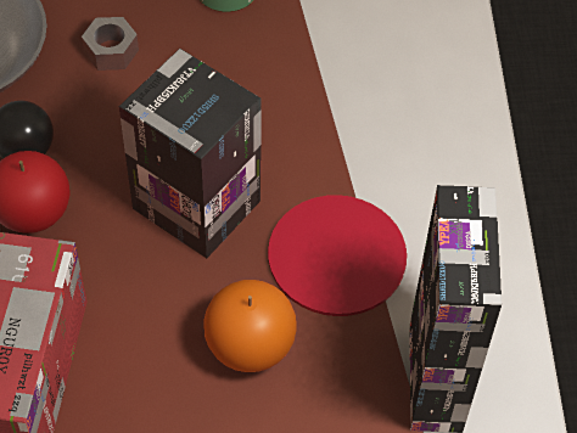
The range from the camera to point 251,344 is 919 mm.
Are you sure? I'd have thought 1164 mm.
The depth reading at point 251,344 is 919 mm.
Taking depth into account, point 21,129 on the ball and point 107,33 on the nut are 140 mm apart.
